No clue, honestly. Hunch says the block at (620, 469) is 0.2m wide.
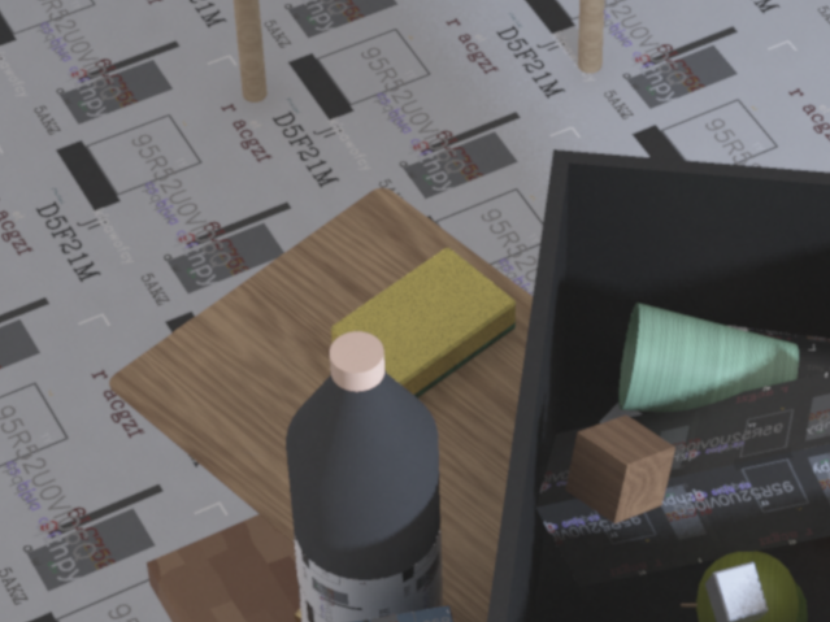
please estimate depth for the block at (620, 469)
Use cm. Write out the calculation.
Physical span ≈ 5.8 cm
Opposite edges: (571, 458), (666, 480)
Span in the image = √((666 − 571)² + (480 − 458)²) = 98 px
Focal length ≈ 3000 px
Depth = focal length × physical span / span in the image = 3000 × 5.8 / 98 = 177.6 cm
